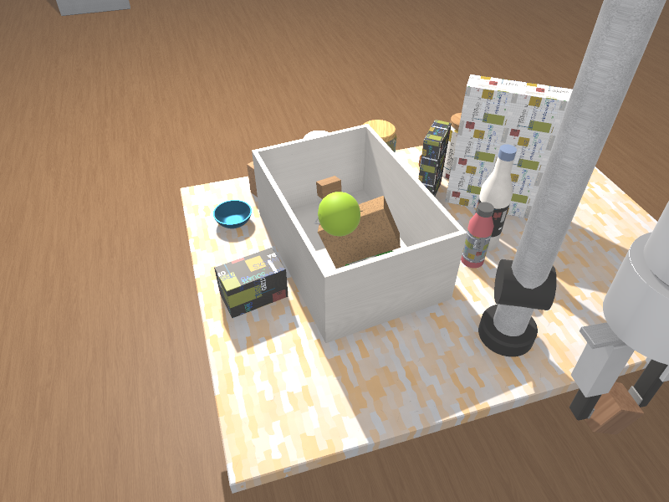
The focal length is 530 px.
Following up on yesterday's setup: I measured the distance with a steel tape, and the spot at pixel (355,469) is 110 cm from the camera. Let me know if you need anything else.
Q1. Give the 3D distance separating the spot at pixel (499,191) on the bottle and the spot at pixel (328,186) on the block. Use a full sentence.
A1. The segment joining the spot at pixel (499,191) on the bottle and the spot at pixel (328,186) on the block has a length of 25.1 cm.

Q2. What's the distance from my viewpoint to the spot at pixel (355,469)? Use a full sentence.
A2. Relative to the camera, the spot at pixel (355,469) sits at a depth of 110 cm.

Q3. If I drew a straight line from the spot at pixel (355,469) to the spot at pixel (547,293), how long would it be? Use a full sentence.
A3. From the spot at pixel (355,469) to the spot at pixel (547,293) it is 64.8 cm.

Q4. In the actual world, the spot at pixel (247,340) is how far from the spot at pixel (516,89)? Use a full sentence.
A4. Going straight from the spot at pixel (247,340) to the spot at pixel (516,89) covers 52.9 cm.

